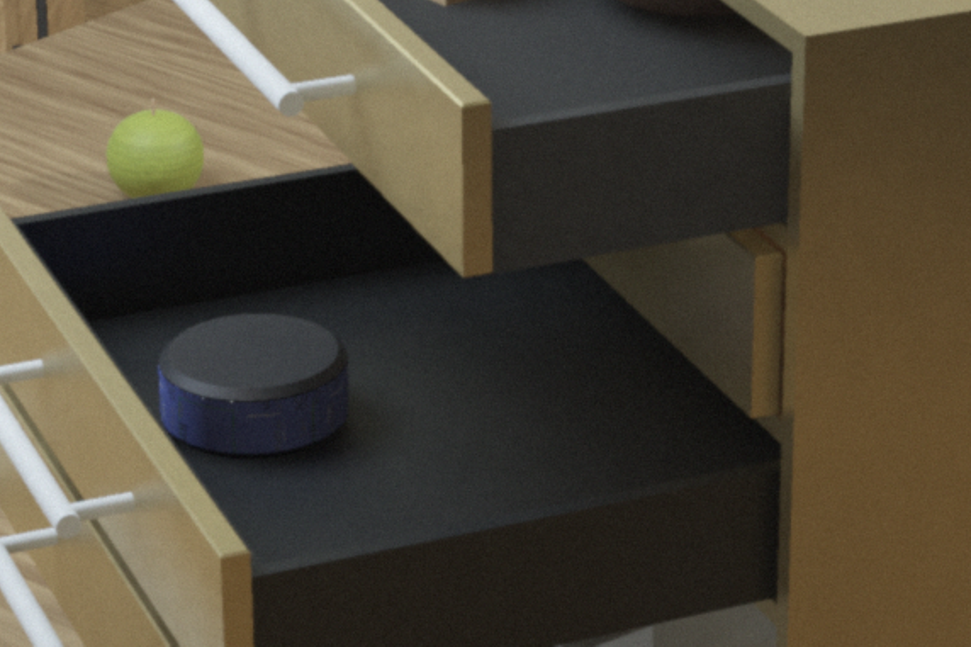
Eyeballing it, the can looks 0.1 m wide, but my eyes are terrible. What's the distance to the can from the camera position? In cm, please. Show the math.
True size ≈ 8.3 cm
Opposite edges: (160, 386), (347, 386)
Apparent size = 347 - 160 = 187 px
Focal length ≈ 3640 px
Depth = focal length × true size / apparent size = 3640 × 8.3 / 187 = 161.6 cm
